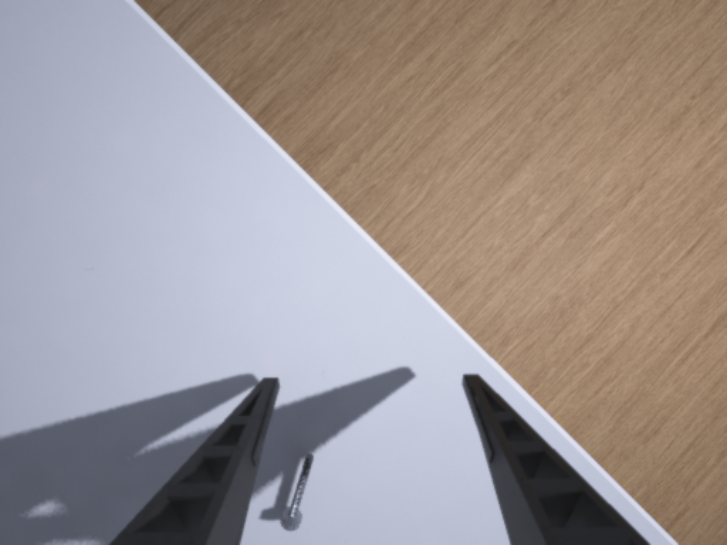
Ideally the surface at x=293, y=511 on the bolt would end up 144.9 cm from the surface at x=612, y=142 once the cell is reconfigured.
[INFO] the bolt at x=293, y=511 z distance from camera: 11.1 cm
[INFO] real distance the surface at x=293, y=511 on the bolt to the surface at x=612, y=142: 125.3 cm
